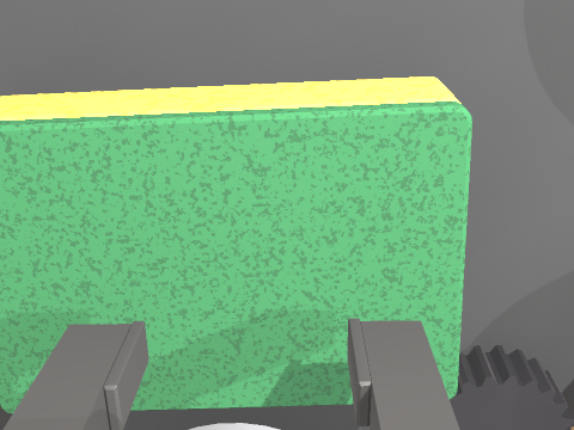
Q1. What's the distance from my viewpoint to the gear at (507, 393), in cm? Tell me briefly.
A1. 16.9 centimetres from the camera.

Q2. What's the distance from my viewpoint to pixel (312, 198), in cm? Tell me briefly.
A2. About 12.8 centimetres from the camera.

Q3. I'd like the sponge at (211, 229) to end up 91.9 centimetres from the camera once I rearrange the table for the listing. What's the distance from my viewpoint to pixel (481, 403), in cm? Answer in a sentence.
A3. That's 17.1 centimetres.

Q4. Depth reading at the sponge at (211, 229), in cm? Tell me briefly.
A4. Roughly 13.3 centimetres.

